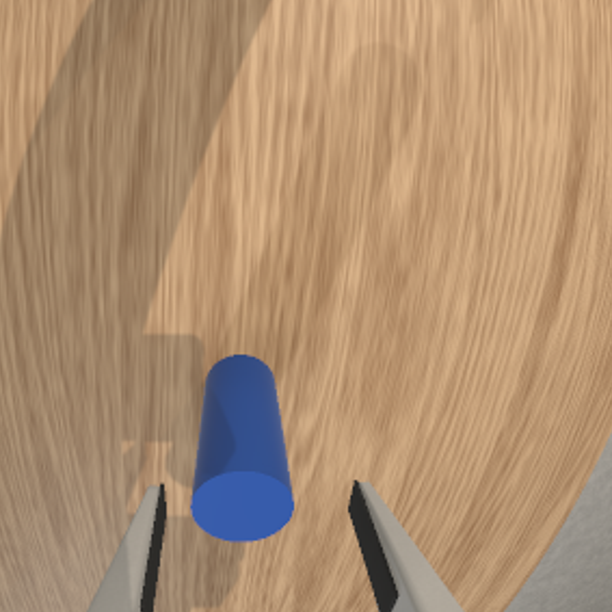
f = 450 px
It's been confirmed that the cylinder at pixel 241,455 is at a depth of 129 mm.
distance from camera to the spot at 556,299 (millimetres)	211
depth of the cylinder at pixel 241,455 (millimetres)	129
